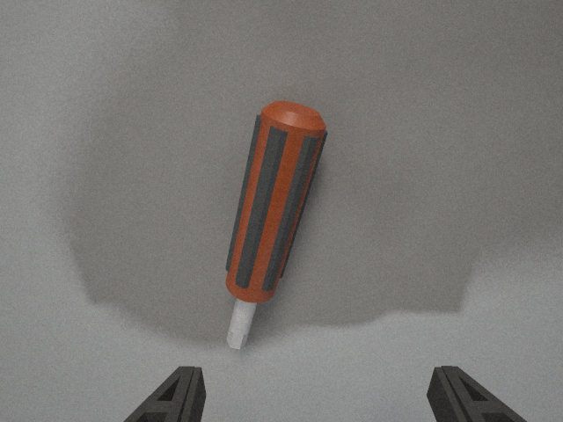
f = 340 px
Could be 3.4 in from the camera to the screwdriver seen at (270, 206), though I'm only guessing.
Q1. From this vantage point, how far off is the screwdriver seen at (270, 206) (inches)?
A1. about 4.3 in

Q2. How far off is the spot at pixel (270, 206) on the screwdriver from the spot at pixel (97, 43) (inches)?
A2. about 3 in

